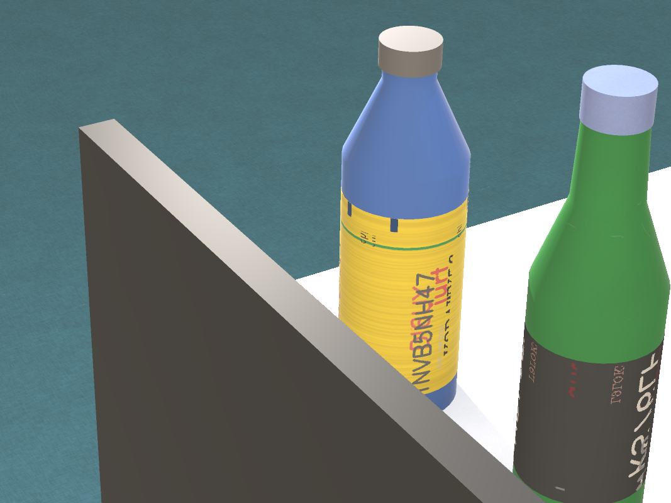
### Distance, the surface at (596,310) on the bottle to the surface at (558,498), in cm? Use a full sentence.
The segment joining the surface at (596,310) on the bottle and the surface at (558,498) has a length of 9.9cm.

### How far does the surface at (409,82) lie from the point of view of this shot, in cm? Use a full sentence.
The surface at (409,82) sits 84.1cm from the camera.

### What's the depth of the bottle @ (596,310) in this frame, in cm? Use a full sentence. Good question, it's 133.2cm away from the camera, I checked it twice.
The z-distance from the camera to the bottle @ (596,310) is 133.2cm.

